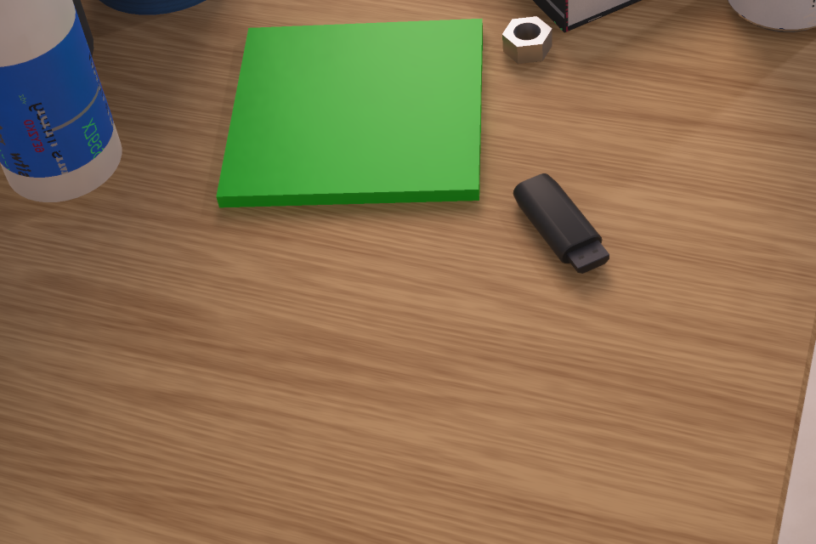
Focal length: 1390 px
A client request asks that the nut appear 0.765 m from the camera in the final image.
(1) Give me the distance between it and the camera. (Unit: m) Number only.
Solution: 0.614
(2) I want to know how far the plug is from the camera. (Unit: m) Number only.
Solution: 0.541
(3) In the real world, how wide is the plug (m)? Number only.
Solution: 0.018
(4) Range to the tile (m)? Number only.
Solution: 0.598
